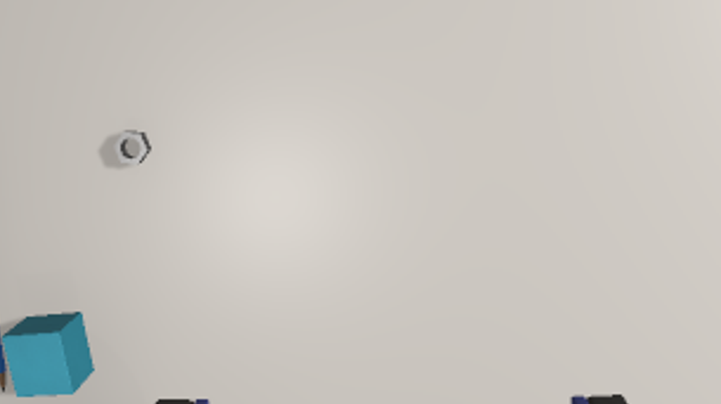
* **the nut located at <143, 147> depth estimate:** 313 millimeters
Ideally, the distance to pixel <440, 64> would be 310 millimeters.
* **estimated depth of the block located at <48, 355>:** 307 millimeters
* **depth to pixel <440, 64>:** 312 millimeters
